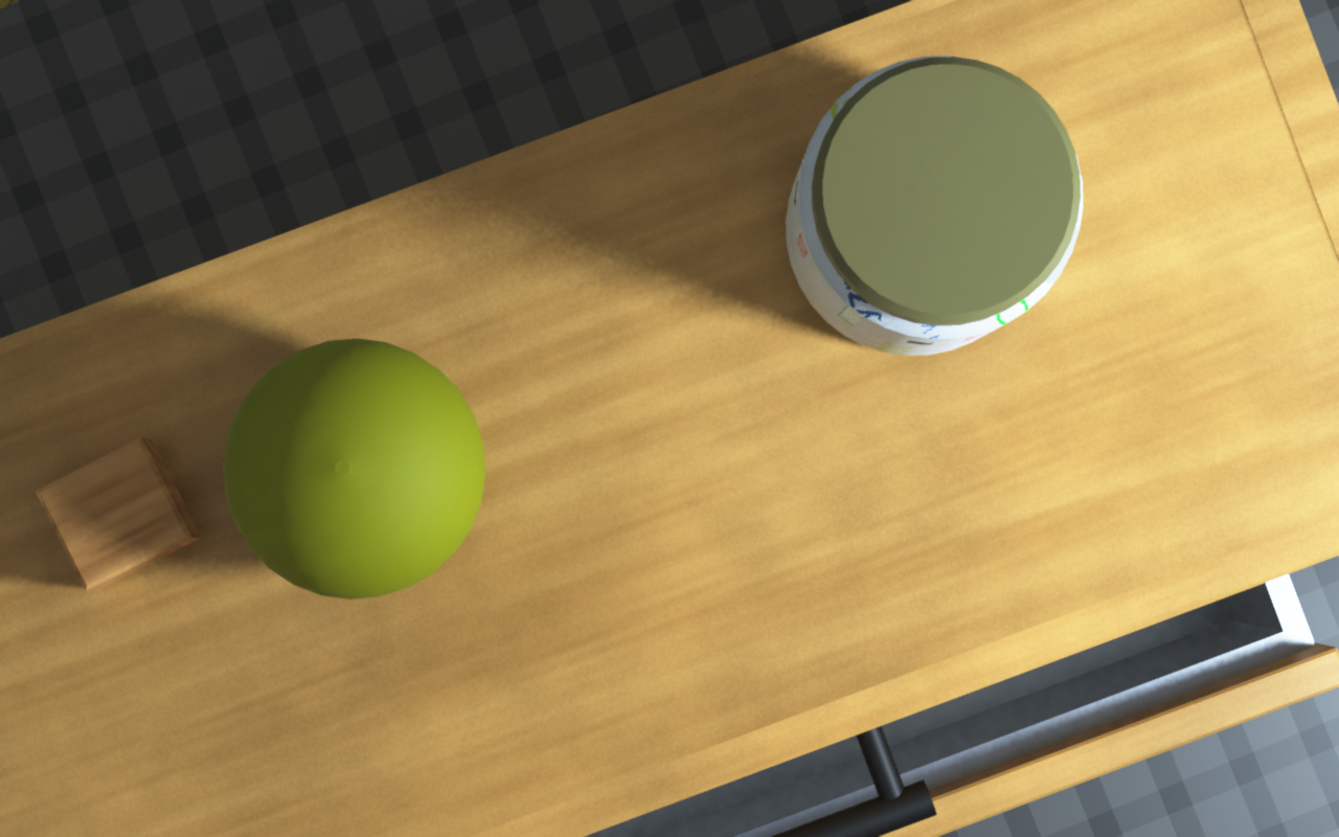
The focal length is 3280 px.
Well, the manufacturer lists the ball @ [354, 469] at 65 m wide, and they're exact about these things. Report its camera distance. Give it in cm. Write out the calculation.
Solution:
65 m can't be right, so I'll go by the picture.
Real size ≈ 6.5 cm
Opposite edges: (246, 397), (461, 540)
Size in the image = sqrt((461 - 246)^2 + (540 - 397)^2) = 258 px
Distance = focal length * real size / size in the image = 3280 * 6.5 / 258 = 82.6 cm
